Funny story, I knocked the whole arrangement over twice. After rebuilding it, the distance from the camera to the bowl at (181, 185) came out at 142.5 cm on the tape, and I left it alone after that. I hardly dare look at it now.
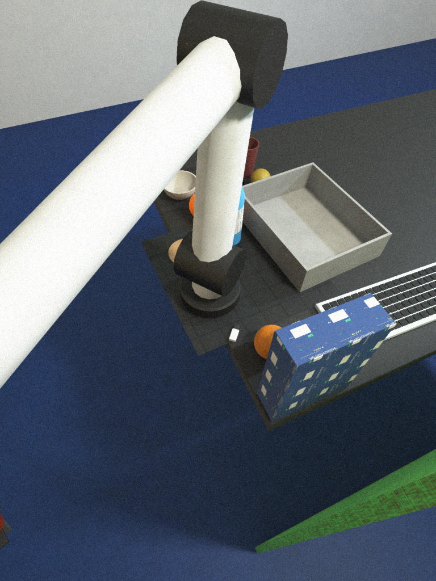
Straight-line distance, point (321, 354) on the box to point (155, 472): 160.5 cm.
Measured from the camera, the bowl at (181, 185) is 142.5 cm away.
